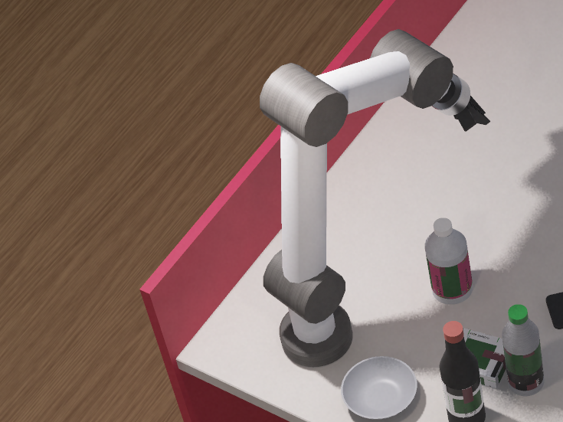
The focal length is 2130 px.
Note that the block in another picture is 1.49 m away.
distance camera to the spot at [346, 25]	5.24 m
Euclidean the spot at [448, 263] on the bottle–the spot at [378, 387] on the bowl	0.23 m
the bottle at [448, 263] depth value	3.47 m
